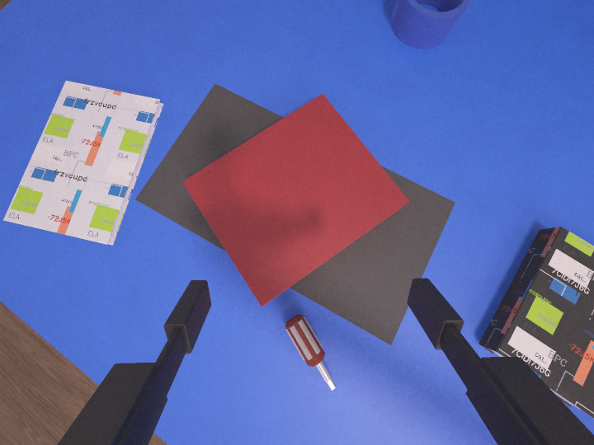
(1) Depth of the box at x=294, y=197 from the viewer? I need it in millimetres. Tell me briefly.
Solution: Estimated at 294 mm.
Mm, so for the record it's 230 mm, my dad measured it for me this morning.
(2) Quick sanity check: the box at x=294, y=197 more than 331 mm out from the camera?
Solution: no
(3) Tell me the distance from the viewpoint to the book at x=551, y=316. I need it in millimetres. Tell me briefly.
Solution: 214 mm.
